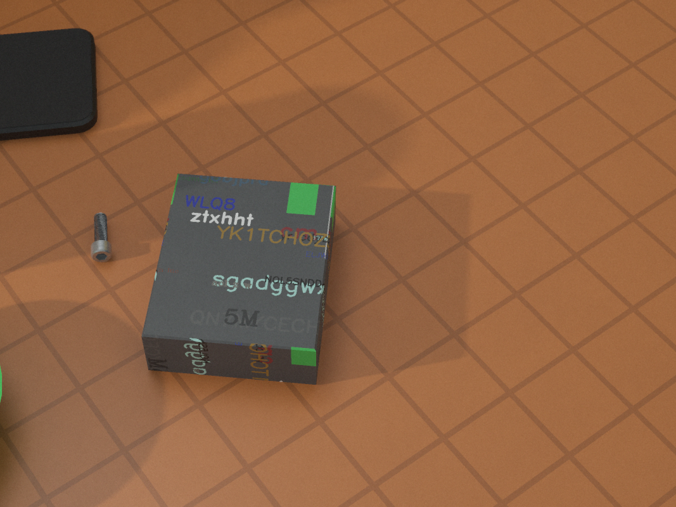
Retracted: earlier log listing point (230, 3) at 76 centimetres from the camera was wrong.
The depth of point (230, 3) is 65.7 centimetres.
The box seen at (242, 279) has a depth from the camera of 51.4 centimetres.
